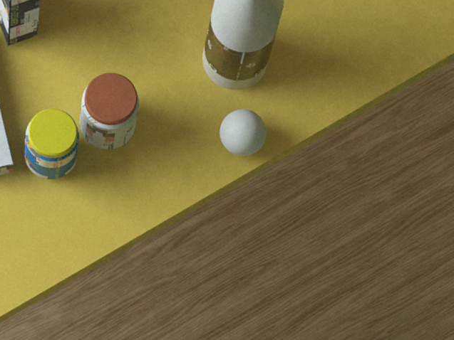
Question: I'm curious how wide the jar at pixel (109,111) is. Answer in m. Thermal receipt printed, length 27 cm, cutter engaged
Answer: 0.07 meters

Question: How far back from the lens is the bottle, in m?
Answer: 4.02 meters

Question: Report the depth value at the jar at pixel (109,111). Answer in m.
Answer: 4.11 meters

